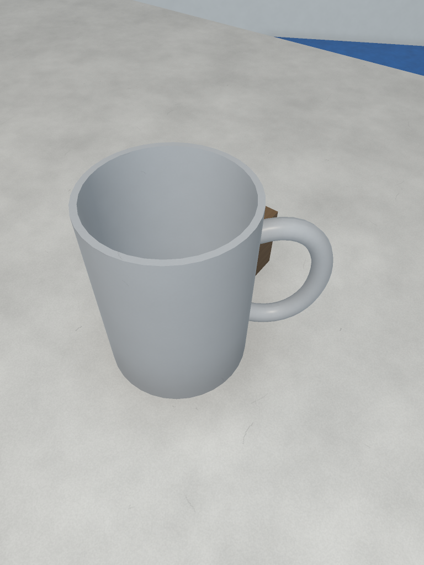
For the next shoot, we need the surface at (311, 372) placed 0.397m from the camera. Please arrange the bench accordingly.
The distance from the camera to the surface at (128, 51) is 0.506m.
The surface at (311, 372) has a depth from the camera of 0.227m.
